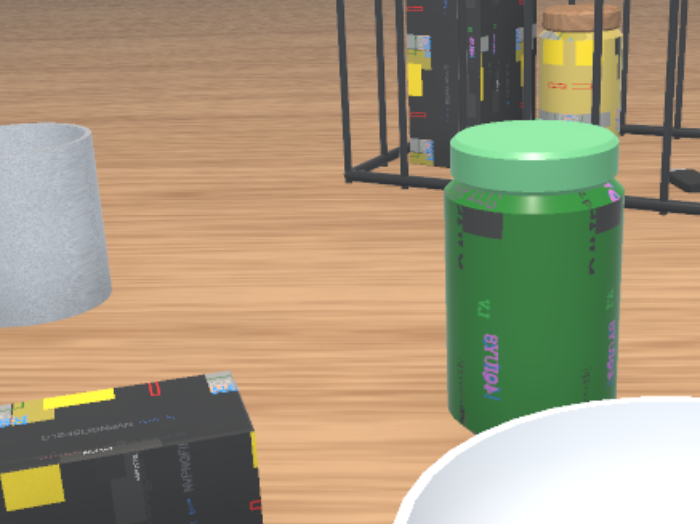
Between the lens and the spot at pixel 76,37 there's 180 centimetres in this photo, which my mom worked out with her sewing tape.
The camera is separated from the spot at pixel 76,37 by 180 centimetres.
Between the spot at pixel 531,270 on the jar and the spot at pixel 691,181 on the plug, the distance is 40 centimetres.
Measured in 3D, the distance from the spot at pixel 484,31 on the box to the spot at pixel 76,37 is 117 centimetres.
